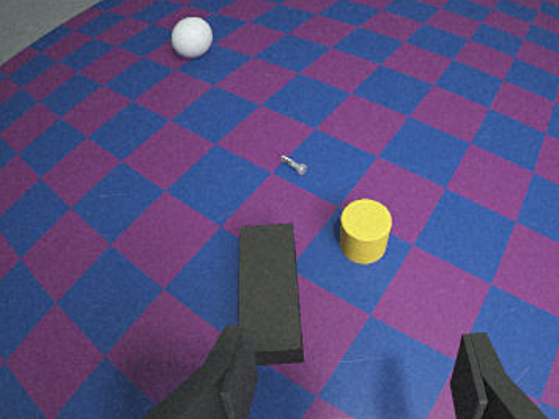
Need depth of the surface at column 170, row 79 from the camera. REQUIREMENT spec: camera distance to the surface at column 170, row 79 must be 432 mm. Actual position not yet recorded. Looks like 362 mm.
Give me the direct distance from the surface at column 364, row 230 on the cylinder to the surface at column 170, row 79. Looks like 243 mm.
